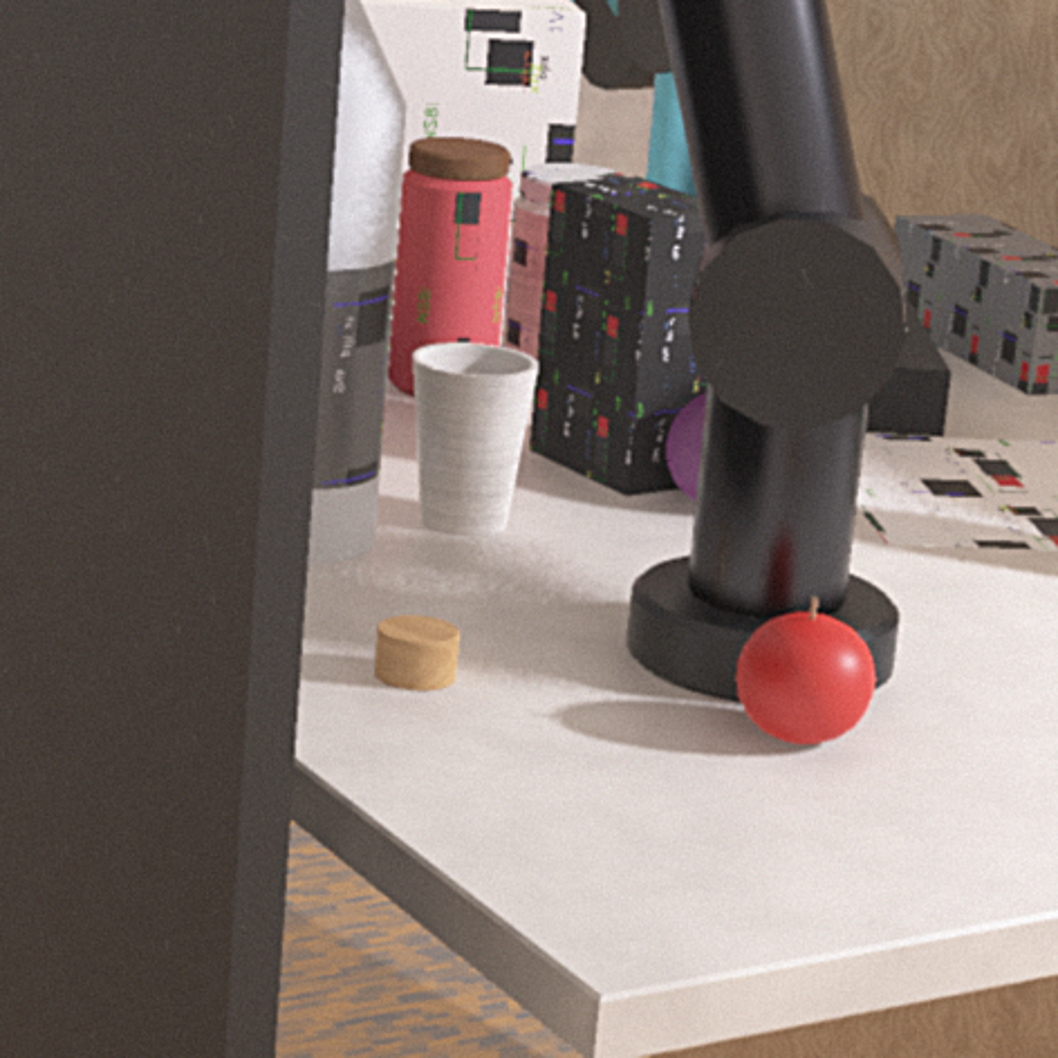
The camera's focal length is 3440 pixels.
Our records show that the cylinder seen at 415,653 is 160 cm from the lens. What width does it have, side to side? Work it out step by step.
Distance from the camera ~ 160.0 cm (given)
Opposite edges: (375, 652), (456, 652)
Size in the image = 456 - 375 = 81 px
Physical size = distance from the camera * size in the image / focal length = 160.0 * 81 / 3440 = 3.8 cm
